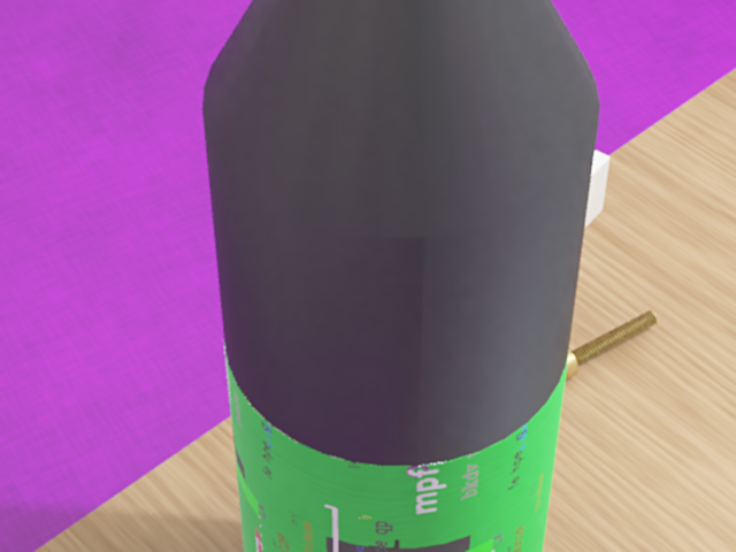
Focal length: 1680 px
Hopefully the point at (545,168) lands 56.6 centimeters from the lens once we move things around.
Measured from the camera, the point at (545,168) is 35 centimeters away.
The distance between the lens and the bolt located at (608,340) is 62.2 centimeters.
